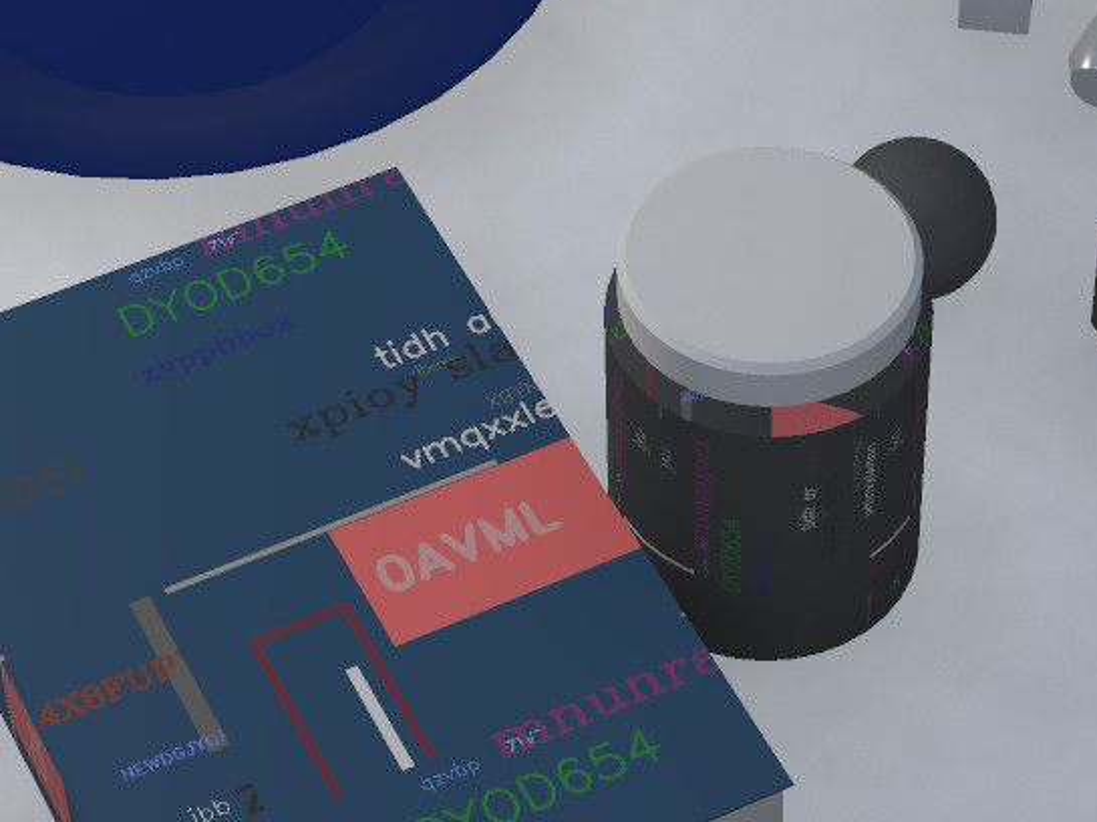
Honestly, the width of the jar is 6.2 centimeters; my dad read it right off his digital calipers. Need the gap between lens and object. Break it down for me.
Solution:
Actual size = 6.2 cm, as given
Endpoints: (606, 403), (926, 403)
Size in the image = 926 - 606 = 320 px
Focal length ≈ 4390 px
Depth = focal length · actual size / size in the image = 4390 · 6.2 / 320 = 85.1 cm
